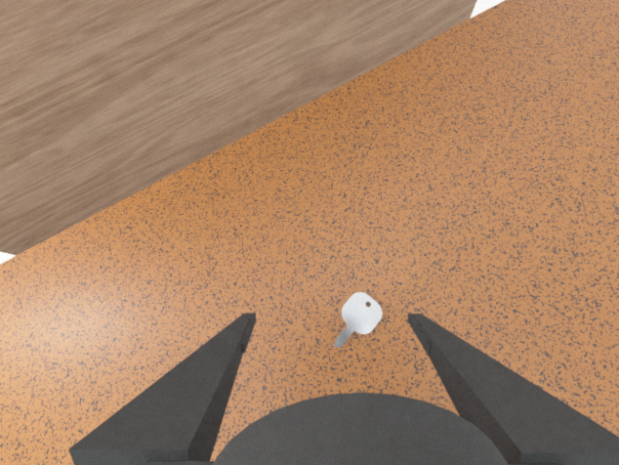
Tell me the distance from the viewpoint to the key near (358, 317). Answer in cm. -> 18.8 cm
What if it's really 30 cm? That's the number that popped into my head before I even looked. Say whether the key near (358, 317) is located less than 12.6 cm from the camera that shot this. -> No
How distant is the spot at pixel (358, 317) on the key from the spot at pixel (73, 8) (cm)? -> 37 cm
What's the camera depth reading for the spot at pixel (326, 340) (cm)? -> 18.8 cm
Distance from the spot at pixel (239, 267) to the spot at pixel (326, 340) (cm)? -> 9.4 cm
